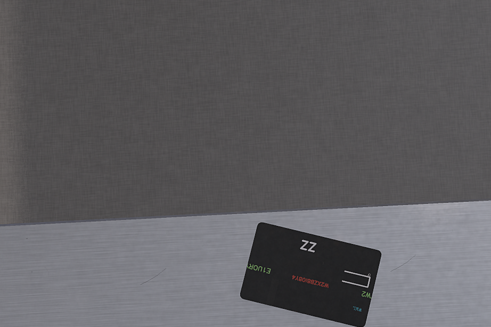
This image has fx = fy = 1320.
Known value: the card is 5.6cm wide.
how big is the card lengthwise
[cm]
9 centimetres.
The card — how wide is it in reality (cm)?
The stated value is 5.6 centimetres.
